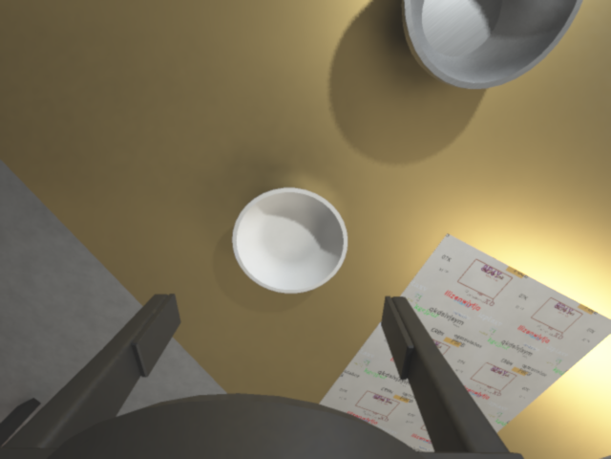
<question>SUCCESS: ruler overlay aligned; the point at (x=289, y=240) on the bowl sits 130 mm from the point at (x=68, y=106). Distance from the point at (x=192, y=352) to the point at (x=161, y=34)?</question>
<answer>I get 190 mm.</answer>
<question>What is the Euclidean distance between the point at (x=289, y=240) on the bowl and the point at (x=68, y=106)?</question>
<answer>Straight line: 130 mm.</answer>
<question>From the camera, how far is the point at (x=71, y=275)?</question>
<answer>It's 759 mm away.</answer>
